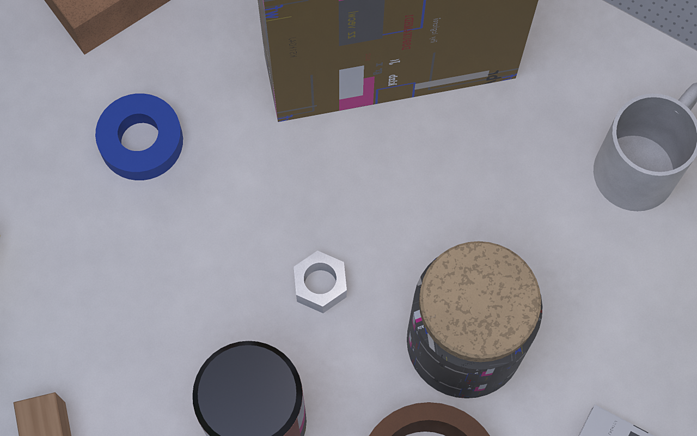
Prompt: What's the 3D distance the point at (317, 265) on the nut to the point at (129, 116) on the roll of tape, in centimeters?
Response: 19.3 centimeters.

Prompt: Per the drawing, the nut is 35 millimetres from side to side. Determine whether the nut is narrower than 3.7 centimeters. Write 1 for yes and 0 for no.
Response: 1

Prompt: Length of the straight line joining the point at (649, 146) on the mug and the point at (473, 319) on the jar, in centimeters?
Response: 24.4 centimeters.

